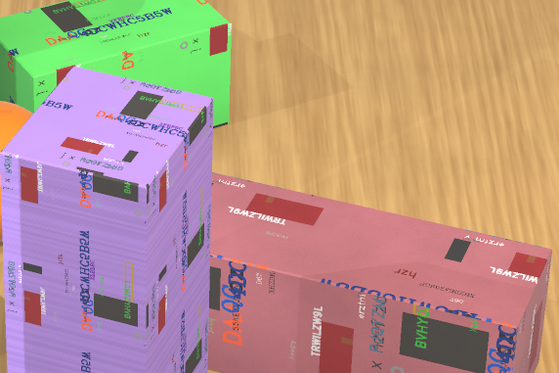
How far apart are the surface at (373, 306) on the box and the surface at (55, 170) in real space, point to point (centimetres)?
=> approximately 21.4 cm
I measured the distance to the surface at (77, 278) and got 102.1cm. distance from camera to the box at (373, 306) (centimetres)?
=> approximately 114.9 cm
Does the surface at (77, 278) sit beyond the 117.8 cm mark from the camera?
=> nope
